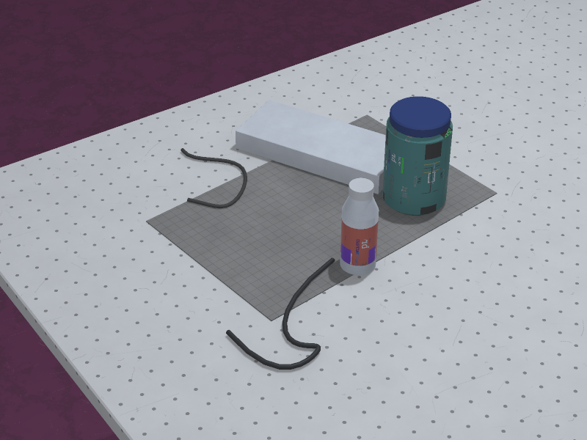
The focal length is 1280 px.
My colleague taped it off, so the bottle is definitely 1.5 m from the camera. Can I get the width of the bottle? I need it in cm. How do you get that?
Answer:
Depth ~ 150.0 cm (your figure)
Edge pixels: (341, 225), (377, 227)
Span in pixels = sqrt((377 - 341)**2 + (227 - 225)**2) = 36 px
Real span = depth * span in pixels / focal length = 150.0 * 36 / 1280 = 4.2 cm
